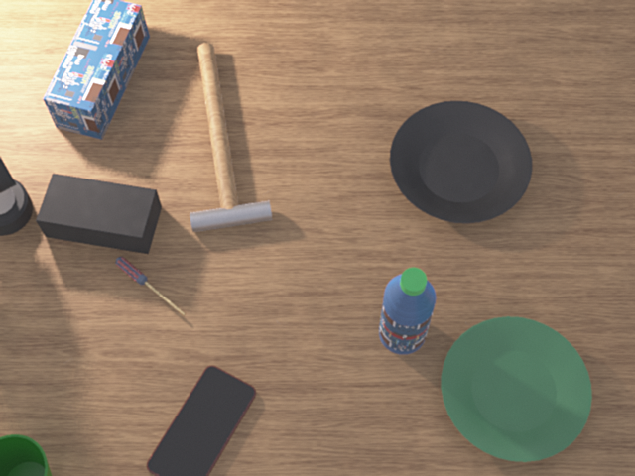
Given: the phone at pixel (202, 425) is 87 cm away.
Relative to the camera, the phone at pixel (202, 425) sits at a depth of 87 cm.
